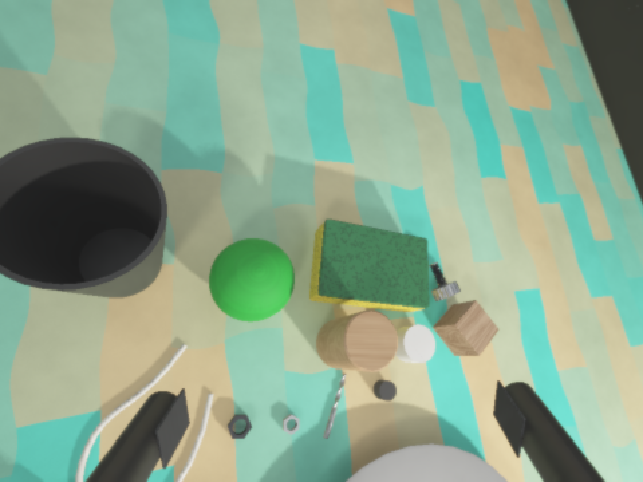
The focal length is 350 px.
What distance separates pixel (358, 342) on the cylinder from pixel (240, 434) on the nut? About 4.7 in, straight-line.
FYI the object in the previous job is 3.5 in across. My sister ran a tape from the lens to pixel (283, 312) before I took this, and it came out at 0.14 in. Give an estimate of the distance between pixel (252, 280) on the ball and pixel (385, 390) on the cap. ~6.3 in
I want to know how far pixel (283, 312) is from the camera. 0.14 in can't be right. It looks like about 12.7 in.
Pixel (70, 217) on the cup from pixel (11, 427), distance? They're about 5.6 in apart.
